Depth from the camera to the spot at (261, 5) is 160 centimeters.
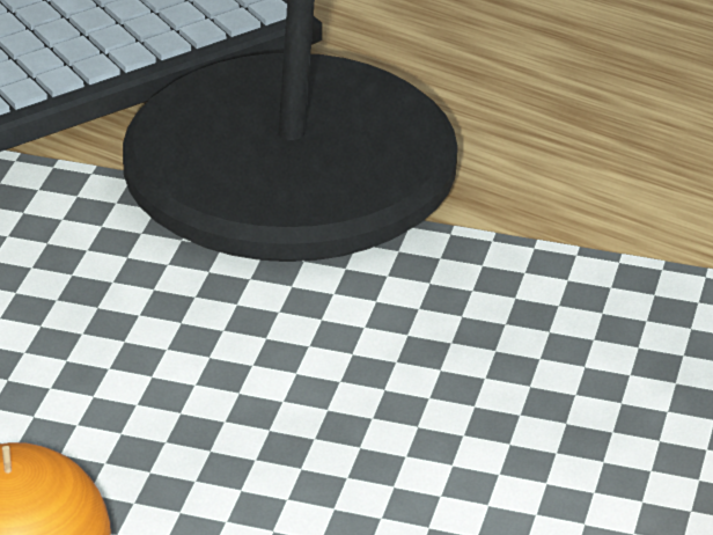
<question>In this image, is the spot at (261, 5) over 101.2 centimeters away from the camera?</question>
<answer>Yes</answer>
